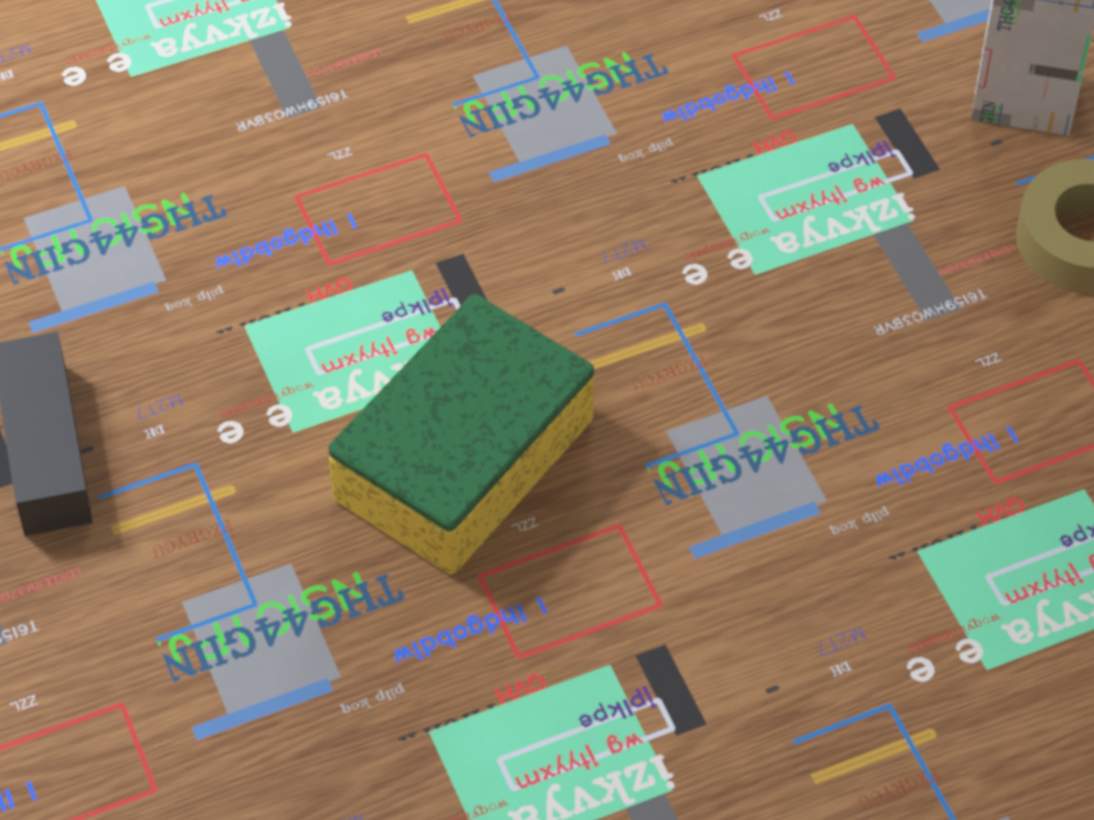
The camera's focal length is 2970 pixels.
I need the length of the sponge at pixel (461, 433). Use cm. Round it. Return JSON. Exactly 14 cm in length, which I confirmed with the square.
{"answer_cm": 14}
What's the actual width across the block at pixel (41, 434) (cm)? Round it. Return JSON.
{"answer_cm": 4}
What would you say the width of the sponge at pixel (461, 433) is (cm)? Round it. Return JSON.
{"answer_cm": 10}
